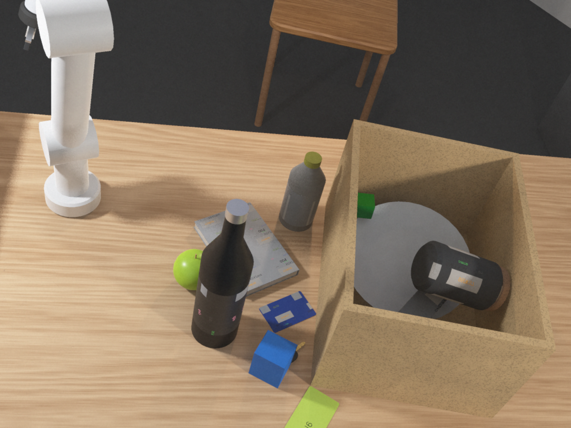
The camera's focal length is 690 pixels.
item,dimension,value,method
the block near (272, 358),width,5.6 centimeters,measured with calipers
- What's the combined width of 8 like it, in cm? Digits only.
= 44.8
